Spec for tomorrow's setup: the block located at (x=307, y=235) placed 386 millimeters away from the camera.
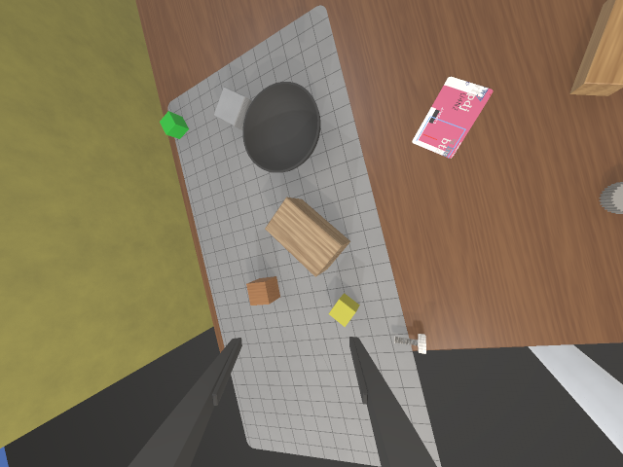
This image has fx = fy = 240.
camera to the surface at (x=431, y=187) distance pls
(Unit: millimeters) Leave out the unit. 316
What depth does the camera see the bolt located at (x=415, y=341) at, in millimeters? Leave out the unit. 324
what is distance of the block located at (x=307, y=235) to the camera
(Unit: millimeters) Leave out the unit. 327
